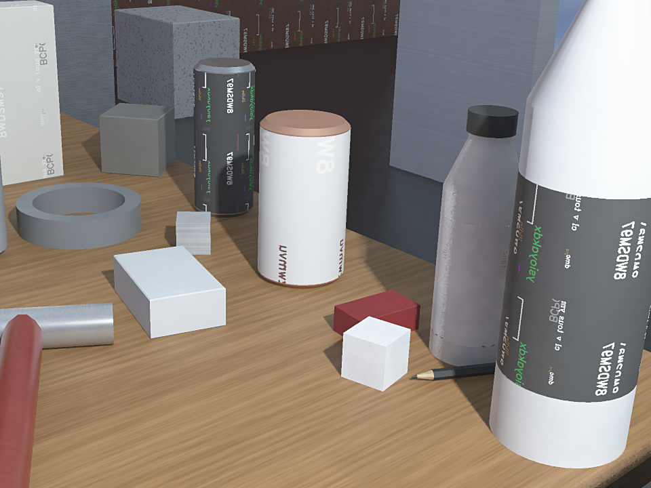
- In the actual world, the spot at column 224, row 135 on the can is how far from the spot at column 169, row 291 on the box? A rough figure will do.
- It's about 23 cm.
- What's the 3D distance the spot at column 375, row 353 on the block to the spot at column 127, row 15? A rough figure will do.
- That's roughly 355 cm.
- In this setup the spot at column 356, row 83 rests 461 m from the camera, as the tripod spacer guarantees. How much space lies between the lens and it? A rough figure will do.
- That 461 m doesn't fit this picture. I'd estimate 461 cm.
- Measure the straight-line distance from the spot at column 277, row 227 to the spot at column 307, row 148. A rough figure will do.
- About 7 cm apart.
